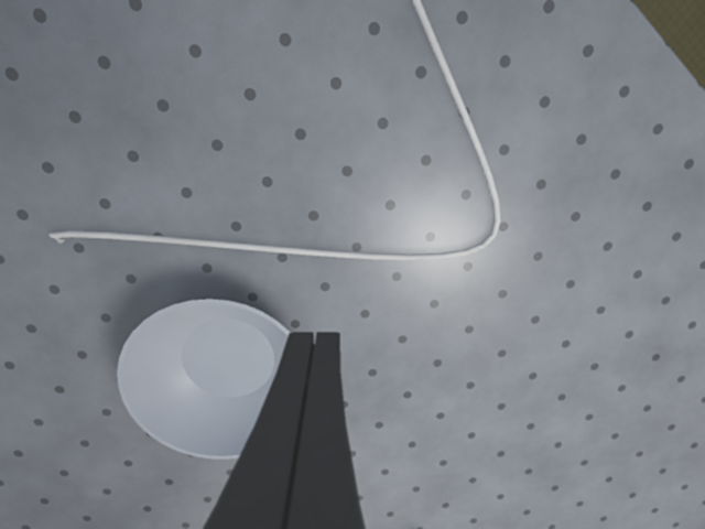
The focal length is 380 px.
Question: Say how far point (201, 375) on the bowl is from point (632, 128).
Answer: Around 14.9 in.

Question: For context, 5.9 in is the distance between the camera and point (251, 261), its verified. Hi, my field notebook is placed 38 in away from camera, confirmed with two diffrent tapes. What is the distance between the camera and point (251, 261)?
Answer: 5.9 in.

